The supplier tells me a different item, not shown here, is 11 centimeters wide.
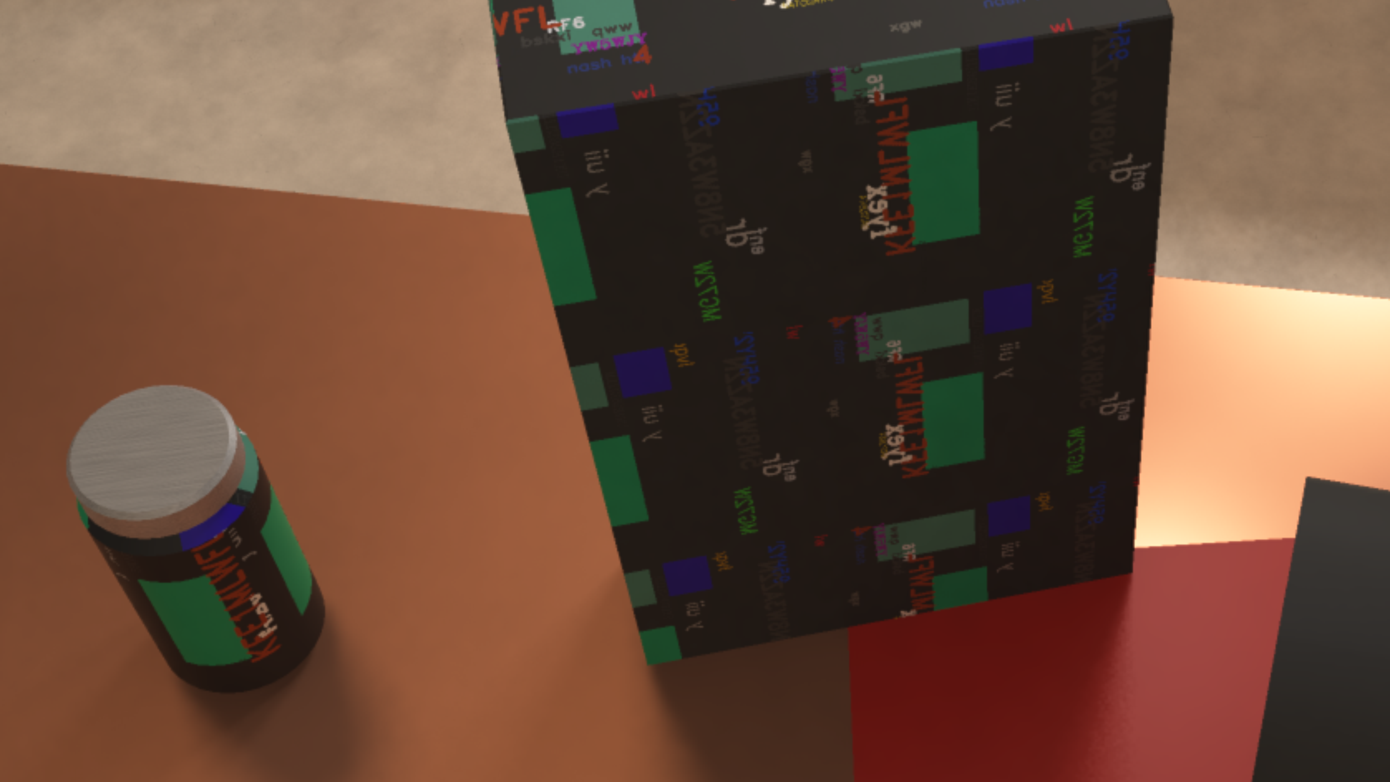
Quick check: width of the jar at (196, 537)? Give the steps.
Depth ~ 81.4 cm
Opposite edges: (121, 584), (274, 492)
Apparent size = sqrt((274 - 121)**2 + (584 - 492)**2) = 179 px
Focal length ~ 2320 px
Physical size = depth * apparent size / focal length = 81.4 * 179 / 2320 = 6.3 cm
